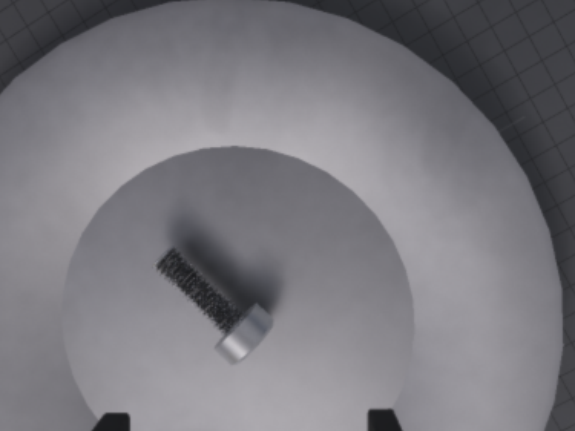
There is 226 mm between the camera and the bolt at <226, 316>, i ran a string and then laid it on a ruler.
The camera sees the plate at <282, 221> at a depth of 235 mm.
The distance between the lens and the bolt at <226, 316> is 226 mm.
